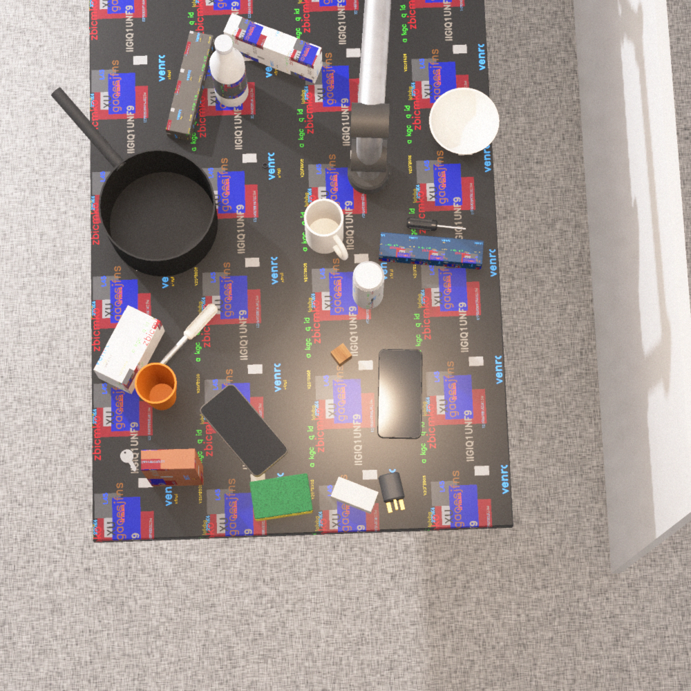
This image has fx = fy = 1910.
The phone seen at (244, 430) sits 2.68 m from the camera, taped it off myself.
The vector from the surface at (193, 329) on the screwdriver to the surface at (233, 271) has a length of 0.11 m.
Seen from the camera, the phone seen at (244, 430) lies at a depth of 2.68 m.
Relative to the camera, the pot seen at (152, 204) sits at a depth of 2.76 m.
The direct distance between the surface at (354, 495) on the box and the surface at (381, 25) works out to 0.64 m.
